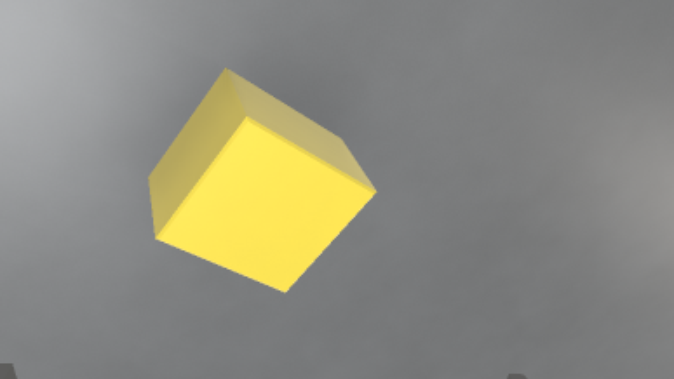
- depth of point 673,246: 34.3 cm.
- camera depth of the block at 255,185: 18.5 cm.
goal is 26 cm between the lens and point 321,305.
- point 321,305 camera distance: 28.4 cm.
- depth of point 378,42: 21.6 cm.
